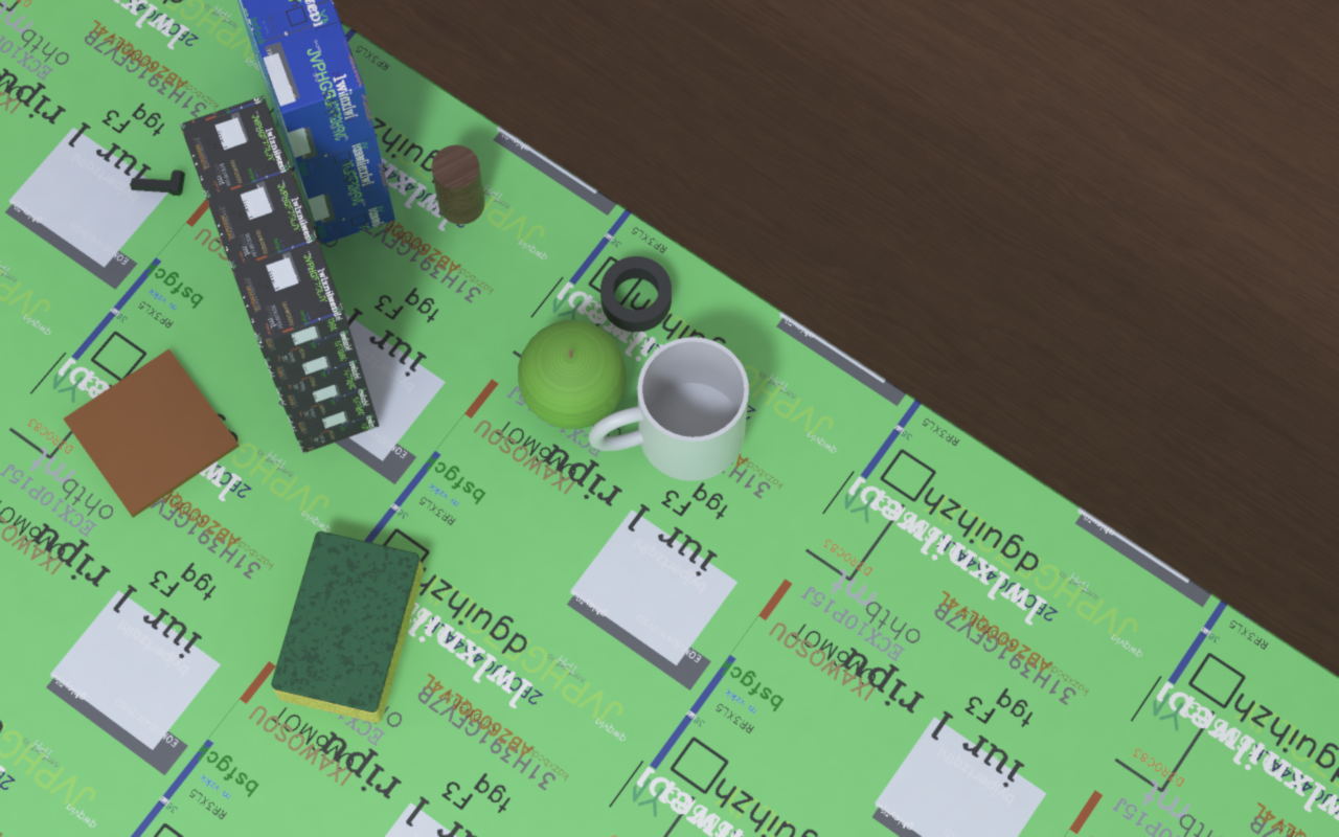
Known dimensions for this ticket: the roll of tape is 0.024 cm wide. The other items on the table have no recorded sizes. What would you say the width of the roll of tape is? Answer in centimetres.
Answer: About 5 cm, going by the photo. Is 0.024 cm a typo?
